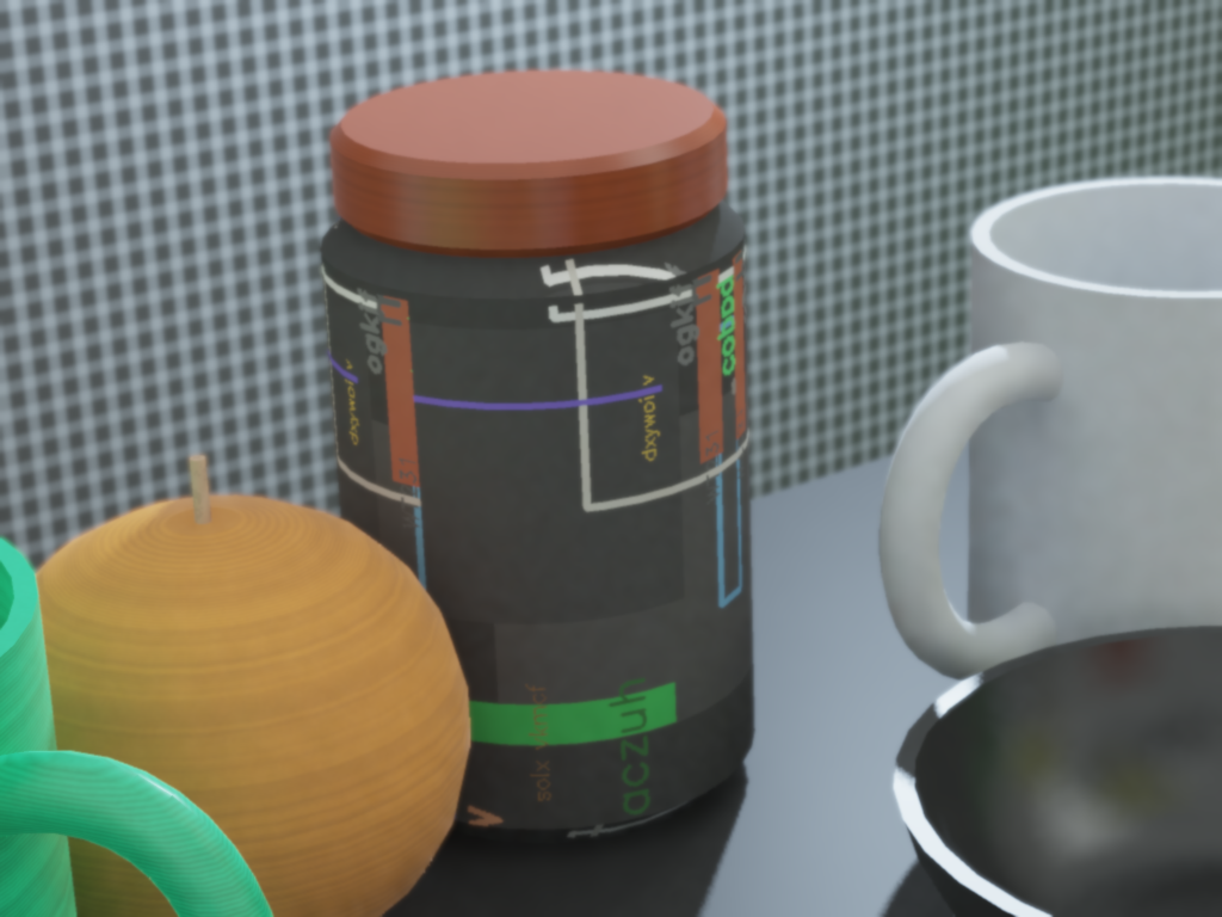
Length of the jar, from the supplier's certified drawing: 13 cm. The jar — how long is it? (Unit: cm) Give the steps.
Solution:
Real span = 13.0 cm (as stated)
So the length is 13.0 cm.
